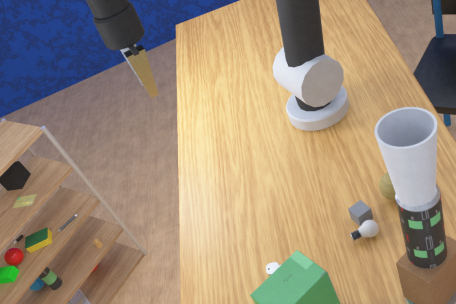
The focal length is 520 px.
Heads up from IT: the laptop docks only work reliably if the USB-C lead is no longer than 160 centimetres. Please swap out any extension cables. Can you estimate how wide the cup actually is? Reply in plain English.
The cup has a width of 5.7 centimetres.
